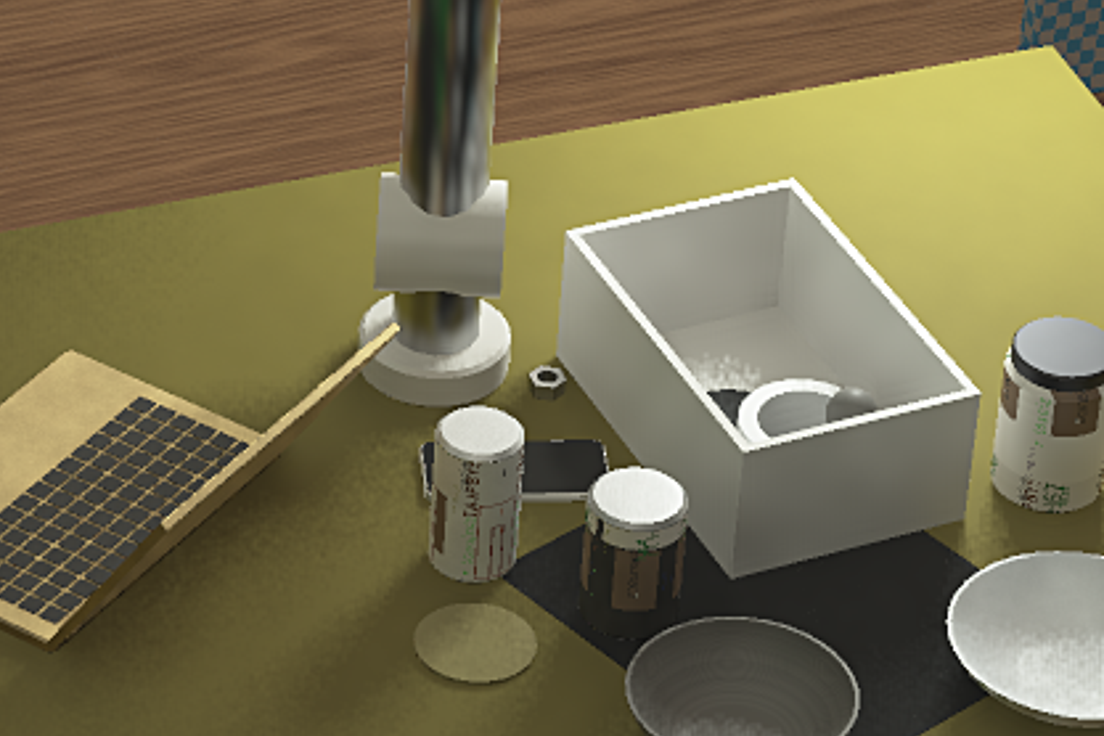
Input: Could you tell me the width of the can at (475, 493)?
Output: The can at (475, 493): about 0.06 m.
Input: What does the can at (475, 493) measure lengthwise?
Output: Roughly 0.13 m.
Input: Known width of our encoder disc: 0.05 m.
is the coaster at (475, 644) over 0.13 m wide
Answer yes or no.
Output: No
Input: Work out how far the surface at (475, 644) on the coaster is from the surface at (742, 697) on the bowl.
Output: Roughly 0.2 m.
